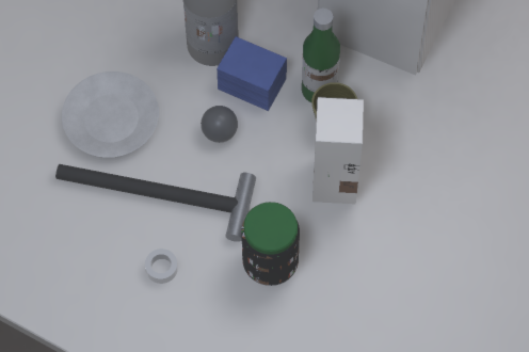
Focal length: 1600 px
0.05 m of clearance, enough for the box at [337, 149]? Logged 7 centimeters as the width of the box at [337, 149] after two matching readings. No.
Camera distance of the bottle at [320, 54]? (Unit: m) ~2.57 m.
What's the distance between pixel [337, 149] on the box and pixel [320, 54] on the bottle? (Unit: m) ~0.19 m.
